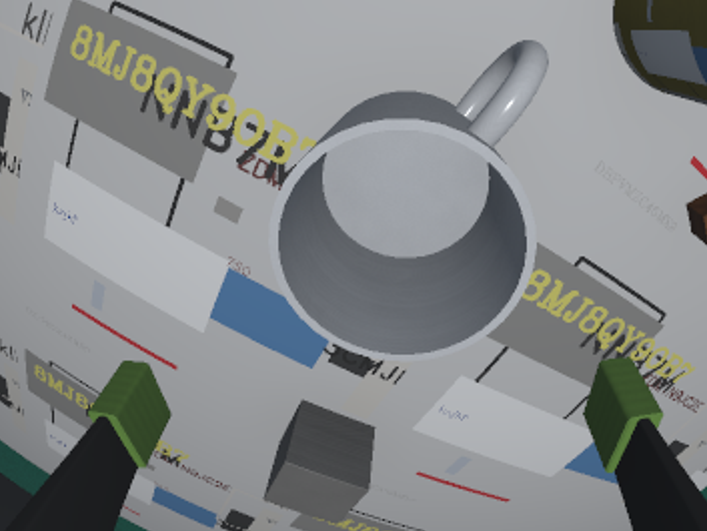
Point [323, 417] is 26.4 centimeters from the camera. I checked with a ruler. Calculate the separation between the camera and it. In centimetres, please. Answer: 26.4 centimeters
